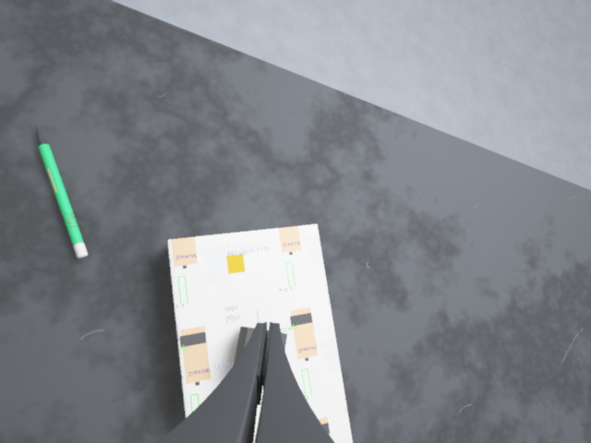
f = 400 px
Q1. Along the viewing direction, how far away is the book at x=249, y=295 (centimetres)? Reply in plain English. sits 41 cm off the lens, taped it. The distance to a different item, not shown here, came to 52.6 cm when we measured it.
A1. Using the given value, 41 cm.

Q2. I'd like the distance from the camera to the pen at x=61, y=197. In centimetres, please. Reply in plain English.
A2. The depth is 40.6 cm.

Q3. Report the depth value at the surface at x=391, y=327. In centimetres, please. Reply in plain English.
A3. It's 50 cm away.

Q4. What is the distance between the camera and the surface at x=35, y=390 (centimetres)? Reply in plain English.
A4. The camera is 37.6 cm from the surface at x=35, y=390.

